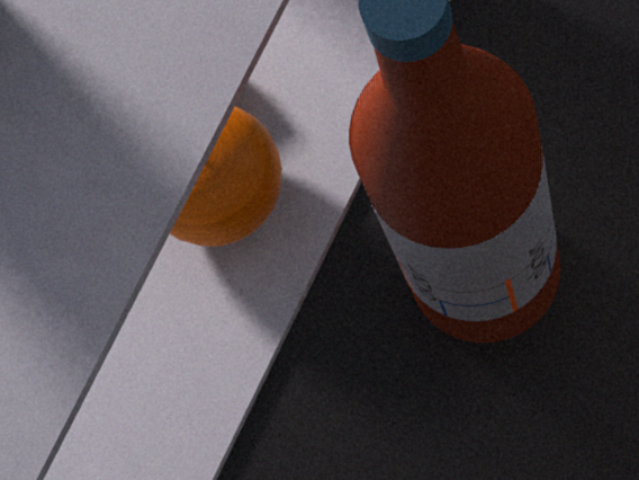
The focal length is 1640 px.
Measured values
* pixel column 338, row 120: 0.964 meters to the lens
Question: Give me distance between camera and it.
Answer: 0.964 meters

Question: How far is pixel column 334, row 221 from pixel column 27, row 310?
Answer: 0.267 meters

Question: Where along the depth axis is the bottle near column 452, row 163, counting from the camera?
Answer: 0.694 meters

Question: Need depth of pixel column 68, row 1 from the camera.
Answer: 0.765 meters

